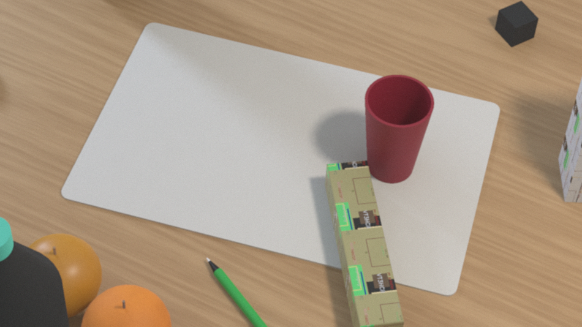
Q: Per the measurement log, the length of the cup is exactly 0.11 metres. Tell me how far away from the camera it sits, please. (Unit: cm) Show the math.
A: Actual size ≈ 11.0 cm (given)
Edge pixels: (399, 75), (399, 182)
Apparent size = 182 - 75 = 107 px
Focal length ≈ 1350 px
Distance from the camera = focal length × actual size / apparent size = 1350 × 11.0 / 107 = 138.8 cm
